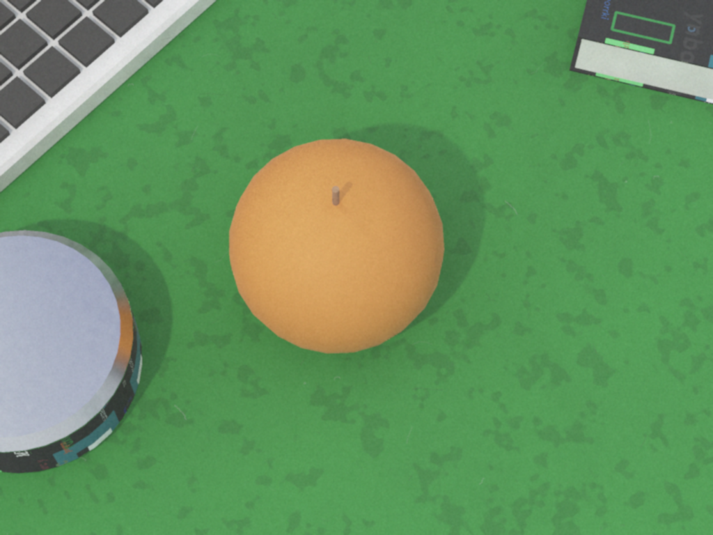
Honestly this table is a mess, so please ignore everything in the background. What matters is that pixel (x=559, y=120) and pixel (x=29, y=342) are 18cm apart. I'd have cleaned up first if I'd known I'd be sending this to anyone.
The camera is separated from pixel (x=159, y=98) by 49.6cm.
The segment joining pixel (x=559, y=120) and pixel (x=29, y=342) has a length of 18cm.
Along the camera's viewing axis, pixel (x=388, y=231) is 41.9cm out.
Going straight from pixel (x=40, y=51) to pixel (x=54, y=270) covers 8.5cm.
